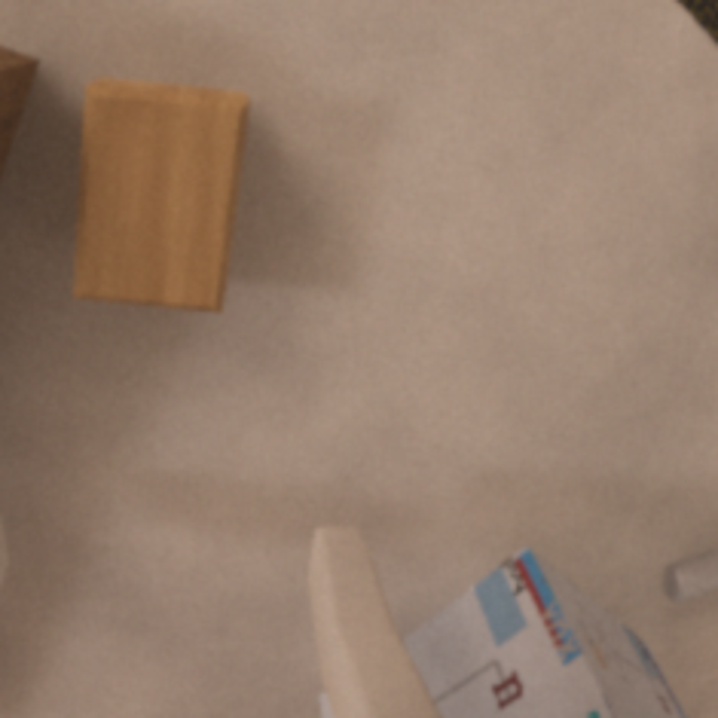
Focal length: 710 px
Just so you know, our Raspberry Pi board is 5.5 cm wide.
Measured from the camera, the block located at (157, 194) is 10.5 cm away.
